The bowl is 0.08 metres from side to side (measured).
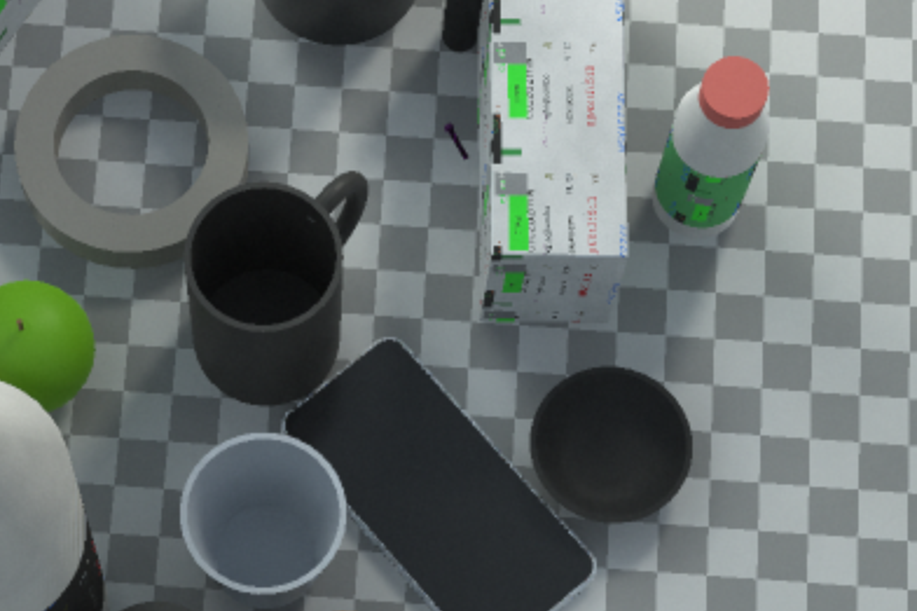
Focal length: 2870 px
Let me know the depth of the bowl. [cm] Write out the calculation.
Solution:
Real size = 8.0 cm (as stated)
Opposite edges: (529, 444), (691, 444)
Size in pixels = 691 − 529 = 162 px
Distance from the camera = focal length × real size / size in pixels = 2870 × 8.0 / 162 = 141.7 cm
